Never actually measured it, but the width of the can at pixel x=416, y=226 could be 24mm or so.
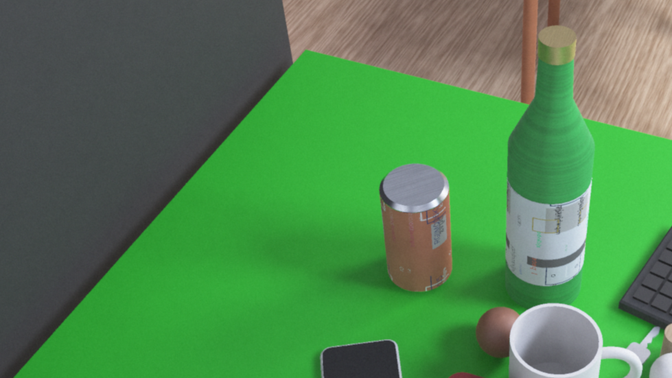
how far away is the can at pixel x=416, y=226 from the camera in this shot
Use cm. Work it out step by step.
True span ≈ 6.3 cm
Edges: (383, 230), (450, 225)
Span in the image = sqrt((450 - 383)^2 + (230 - 225)^2) = 67 px
Focal length ≈ 980 px
Depth = focal length * true span / span in the image = 980 * 6.3 / 67 = 92.1 cm
